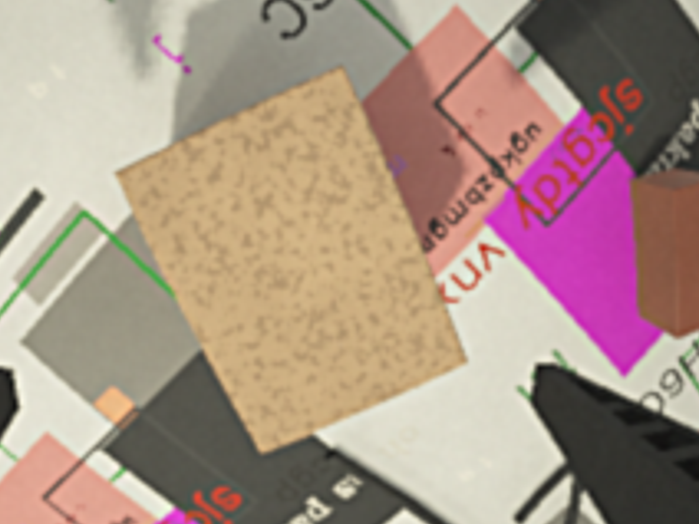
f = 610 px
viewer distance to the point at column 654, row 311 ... 24.6 centimetres
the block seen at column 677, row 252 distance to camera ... 22 centimetres
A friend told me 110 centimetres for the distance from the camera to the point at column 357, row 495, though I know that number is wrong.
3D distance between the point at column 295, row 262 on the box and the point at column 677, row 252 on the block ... 16.1 centimetres
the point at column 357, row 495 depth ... 26.7 centimetres
